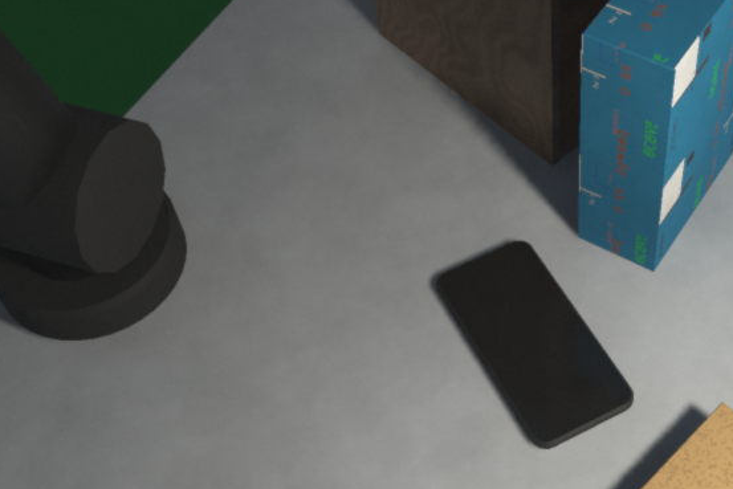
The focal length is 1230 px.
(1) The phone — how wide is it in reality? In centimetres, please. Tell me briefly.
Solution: Maybe 7.4 centimetres.
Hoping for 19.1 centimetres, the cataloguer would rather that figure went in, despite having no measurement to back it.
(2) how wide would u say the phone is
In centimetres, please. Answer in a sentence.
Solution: It's about 7.4 centimetres across.
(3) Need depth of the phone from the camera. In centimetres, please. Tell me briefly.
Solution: 82 centimetres, roughly.
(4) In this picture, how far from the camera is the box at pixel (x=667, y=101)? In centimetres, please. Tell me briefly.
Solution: Roughly 72 centimetres.
